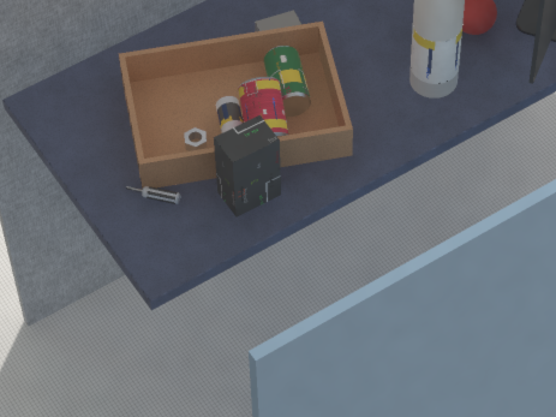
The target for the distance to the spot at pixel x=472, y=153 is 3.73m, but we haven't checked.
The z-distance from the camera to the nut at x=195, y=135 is 3.32m.
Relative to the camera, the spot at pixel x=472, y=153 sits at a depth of 4.5m.
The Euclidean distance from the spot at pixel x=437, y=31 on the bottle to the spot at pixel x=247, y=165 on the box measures 0.42m.
